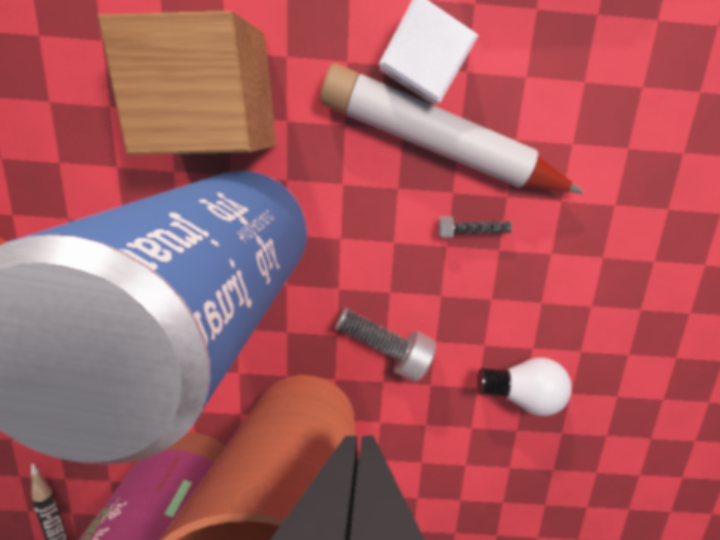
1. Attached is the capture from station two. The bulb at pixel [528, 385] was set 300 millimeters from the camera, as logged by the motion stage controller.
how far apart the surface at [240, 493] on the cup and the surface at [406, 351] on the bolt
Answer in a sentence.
I get 134 millimeters.
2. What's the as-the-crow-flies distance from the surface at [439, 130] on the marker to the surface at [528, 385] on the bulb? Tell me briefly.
170 millimeters
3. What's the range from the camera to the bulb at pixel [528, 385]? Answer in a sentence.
The stated value is 300 millimeters.
